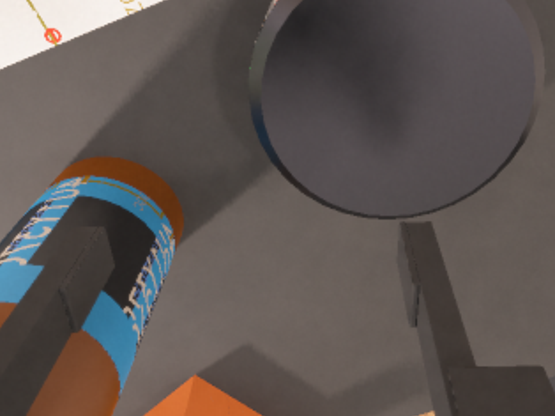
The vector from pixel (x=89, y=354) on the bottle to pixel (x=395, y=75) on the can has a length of 0.107 metres.
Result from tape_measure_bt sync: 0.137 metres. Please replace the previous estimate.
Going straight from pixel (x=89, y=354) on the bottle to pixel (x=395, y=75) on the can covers 0.137 metres.
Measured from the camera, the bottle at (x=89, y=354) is 0.183 metres away.
